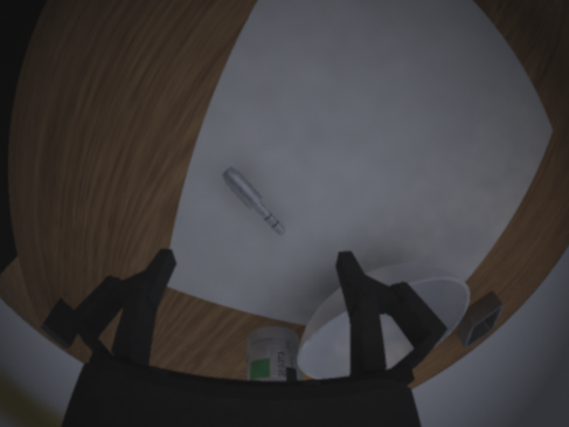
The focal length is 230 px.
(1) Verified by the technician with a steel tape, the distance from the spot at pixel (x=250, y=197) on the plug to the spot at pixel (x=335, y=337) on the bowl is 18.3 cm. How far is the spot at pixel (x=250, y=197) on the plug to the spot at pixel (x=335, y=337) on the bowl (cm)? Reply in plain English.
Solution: Straight line: 18.3 centimetres.
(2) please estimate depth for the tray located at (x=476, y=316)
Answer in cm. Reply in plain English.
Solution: 24.2 centimetres from the camera.
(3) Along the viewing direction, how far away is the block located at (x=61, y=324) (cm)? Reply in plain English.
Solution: It's 19.1 centimetres away.
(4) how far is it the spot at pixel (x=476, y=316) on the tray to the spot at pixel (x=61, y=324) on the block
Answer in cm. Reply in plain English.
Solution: 60.8 centimetres
